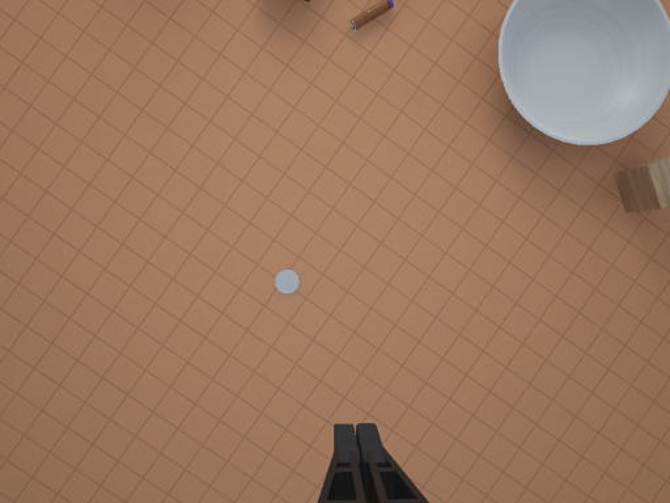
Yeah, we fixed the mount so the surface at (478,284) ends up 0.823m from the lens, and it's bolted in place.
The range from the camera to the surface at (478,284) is 0.823m.
